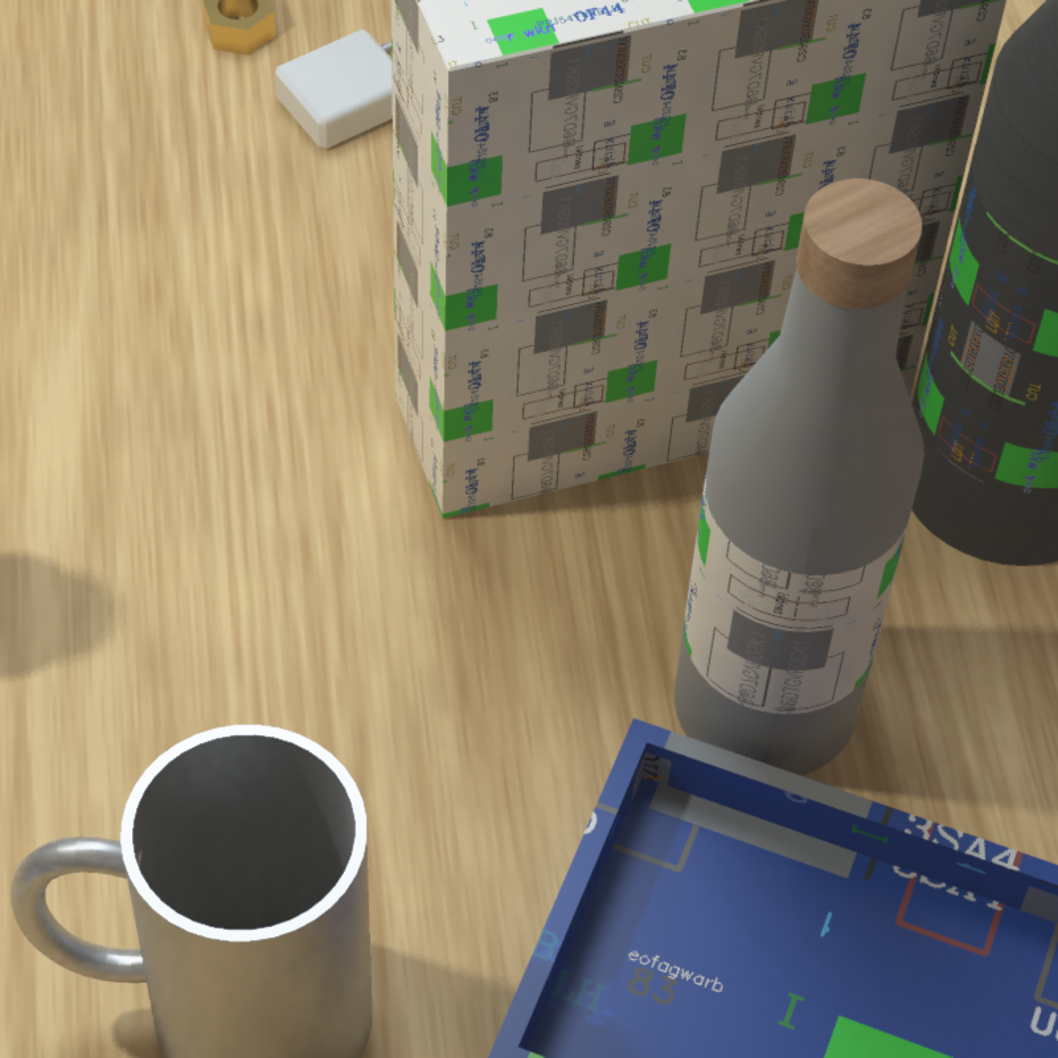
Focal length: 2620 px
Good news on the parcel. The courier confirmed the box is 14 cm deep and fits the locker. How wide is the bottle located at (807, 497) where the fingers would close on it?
5.8 cm
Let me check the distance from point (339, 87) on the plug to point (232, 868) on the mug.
35.2 cm
